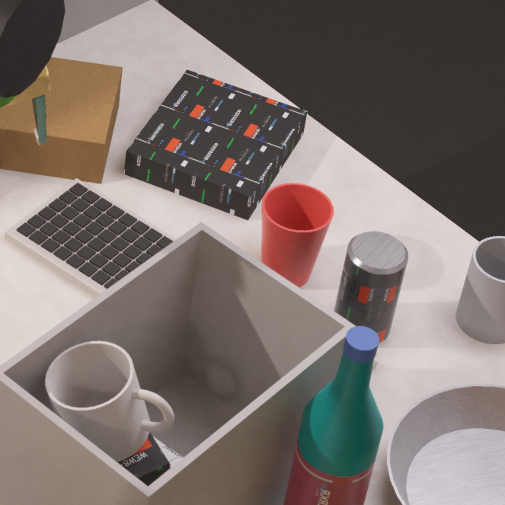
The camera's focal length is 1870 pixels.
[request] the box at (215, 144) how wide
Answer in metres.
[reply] Measured across, the box at (215, 144) comes to 0.17 m.
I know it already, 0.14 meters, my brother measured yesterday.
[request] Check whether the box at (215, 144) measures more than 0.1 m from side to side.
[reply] yes
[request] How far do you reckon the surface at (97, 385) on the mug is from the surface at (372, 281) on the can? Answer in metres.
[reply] The direct distance between the surface at (97, 385) on the mug and the surface at (372, 281) on the can works out to 0.3 m.
